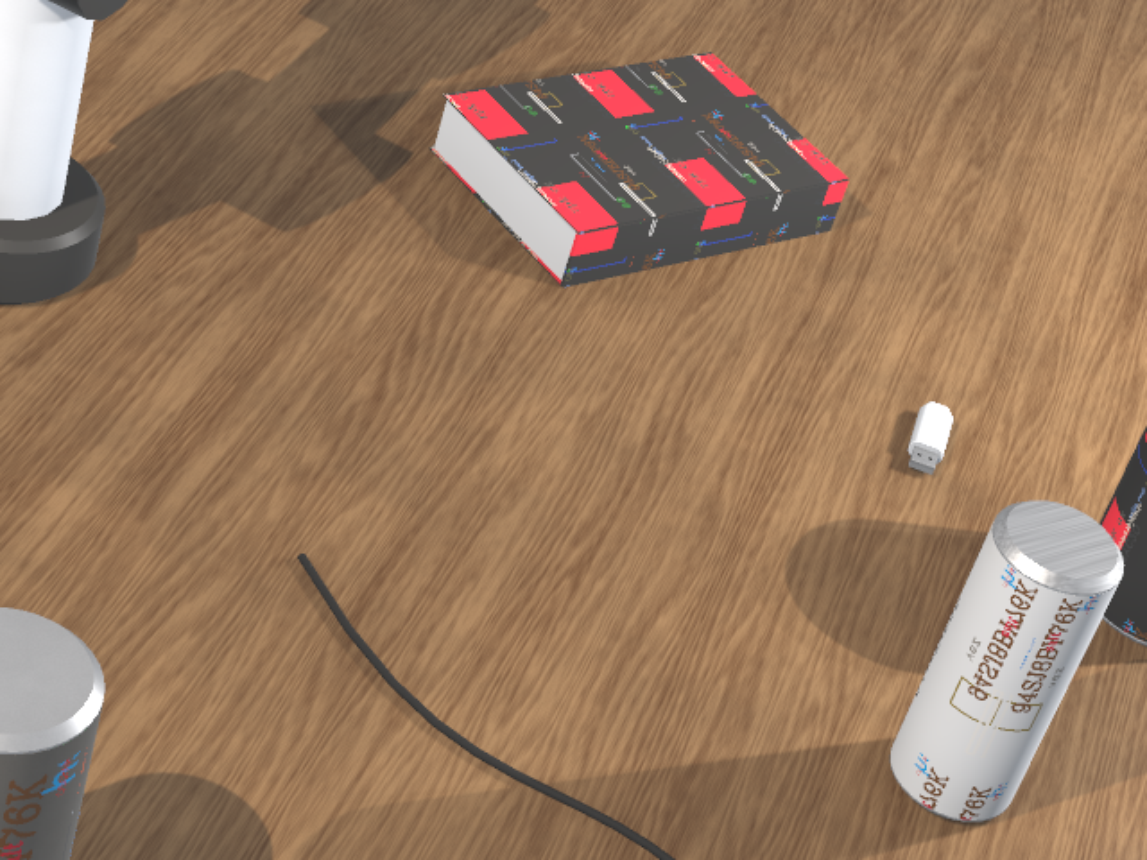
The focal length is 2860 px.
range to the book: 142.4 cm
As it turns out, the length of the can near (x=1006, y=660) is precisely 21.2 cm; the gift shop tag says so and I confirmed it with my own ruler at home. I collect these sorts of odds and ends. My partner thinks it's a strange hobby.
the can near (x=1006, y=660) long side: 21.2 cm
